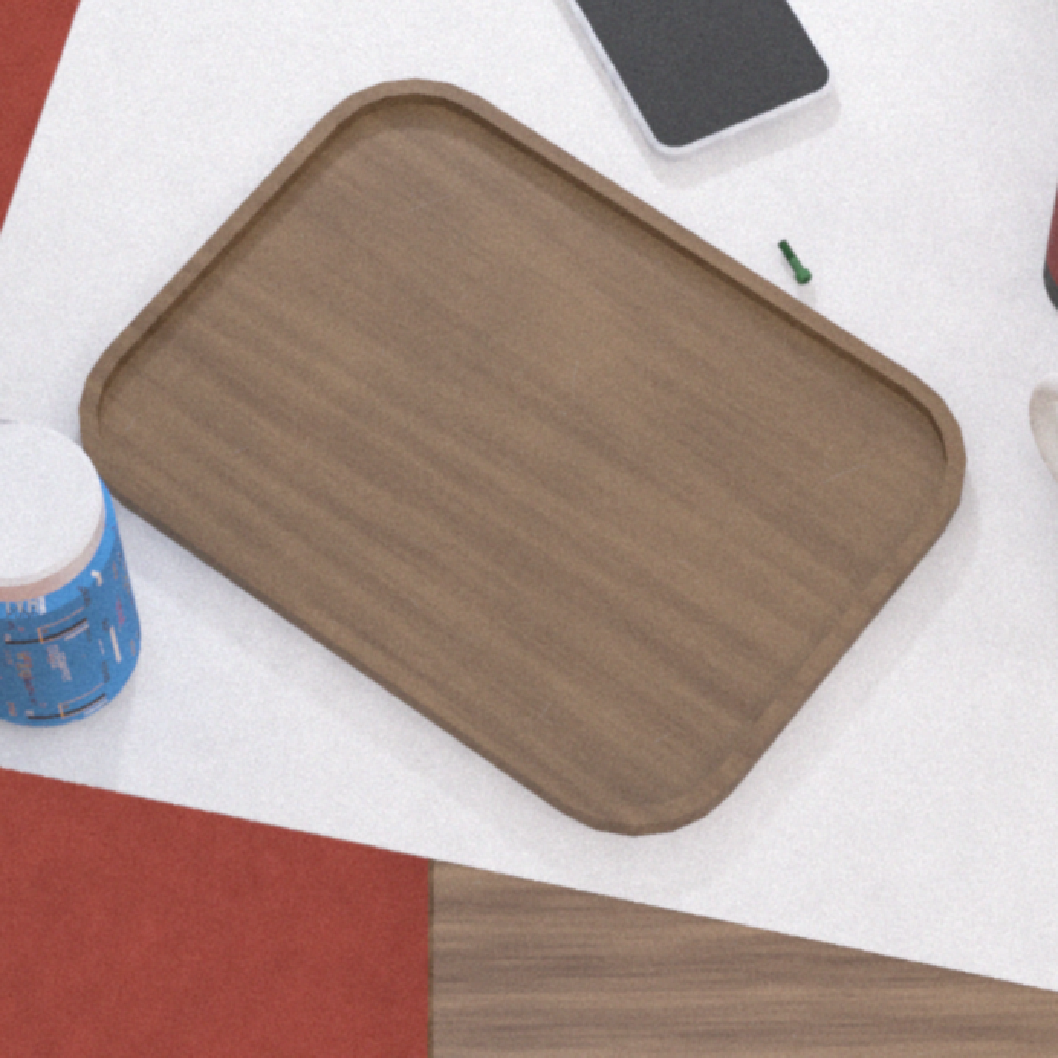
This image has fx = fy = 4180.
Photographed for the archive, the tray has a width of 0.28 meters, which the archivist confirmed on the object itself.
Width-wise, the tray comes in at 0.28 meters.
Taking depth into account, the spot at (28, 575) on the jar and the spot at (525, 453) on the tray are 0.22 meters apart.
